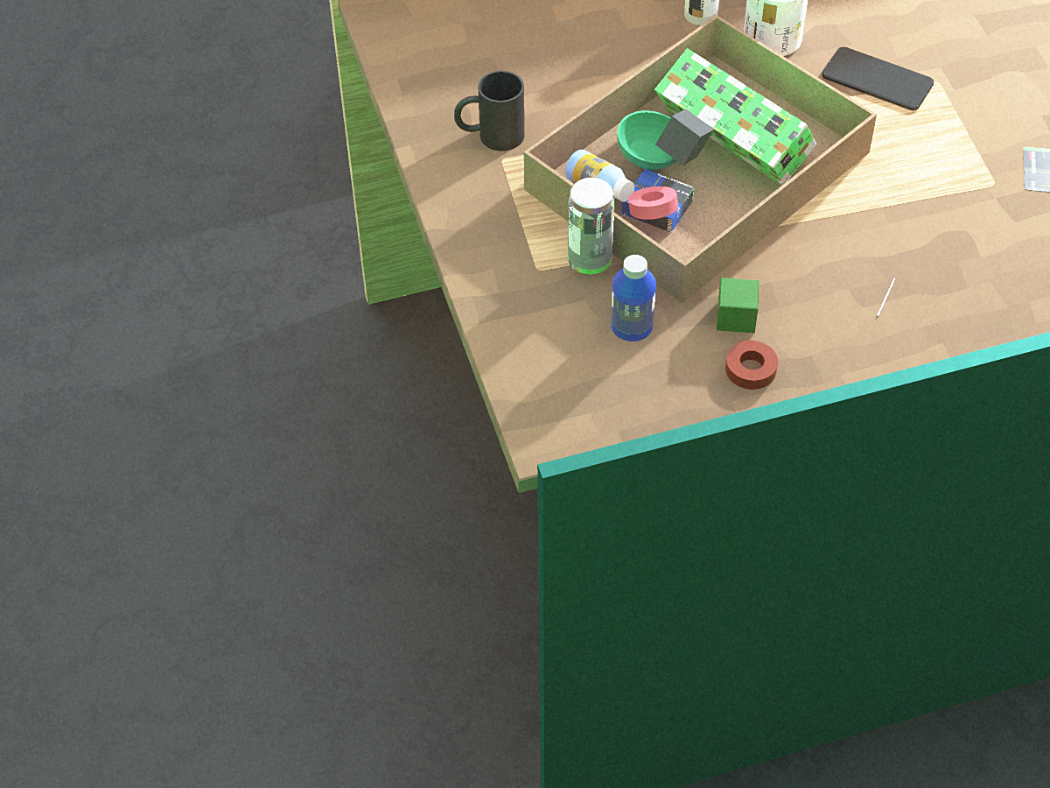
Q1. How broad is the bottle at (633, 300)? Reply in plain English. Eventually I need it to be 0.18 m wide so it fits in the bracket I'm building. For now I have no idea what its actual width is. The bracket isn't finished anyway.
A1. It measures about 0.05 m.

